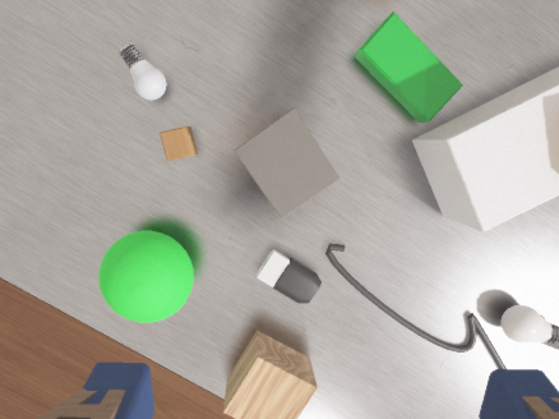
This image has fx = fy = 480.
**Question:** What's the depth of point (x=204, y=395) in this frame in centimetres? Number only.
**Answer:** 123.7

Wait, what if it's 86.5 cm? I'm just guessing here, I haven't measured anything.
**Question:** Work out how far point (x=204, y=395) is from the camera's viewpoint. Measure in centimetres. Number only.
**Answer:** 123.7

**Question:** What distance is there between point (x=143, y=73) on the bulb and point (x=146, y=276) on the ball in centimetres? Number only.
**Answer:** 12.6

